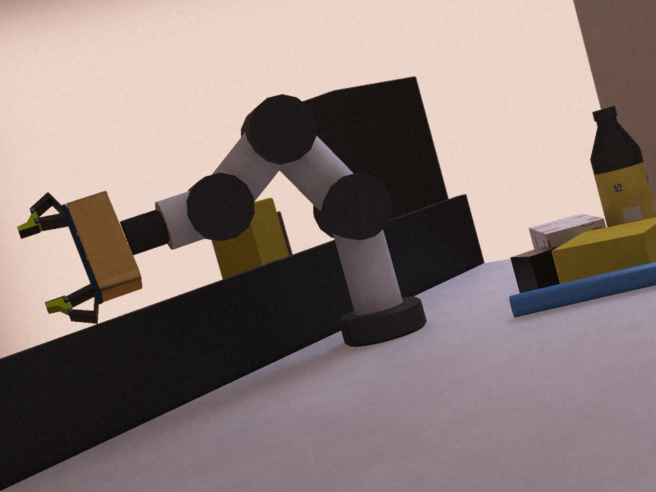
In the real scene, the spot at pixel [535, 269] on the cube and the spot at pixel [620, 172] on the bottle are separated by 7in, point to point.
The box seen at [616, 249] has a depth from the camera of 46.2in.
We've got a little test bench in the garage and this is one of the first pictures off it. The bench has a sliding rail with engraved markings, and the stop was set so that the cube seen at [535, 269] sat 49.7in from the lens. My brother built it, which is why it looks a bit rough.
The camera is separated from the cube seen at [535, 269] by 49.7in.
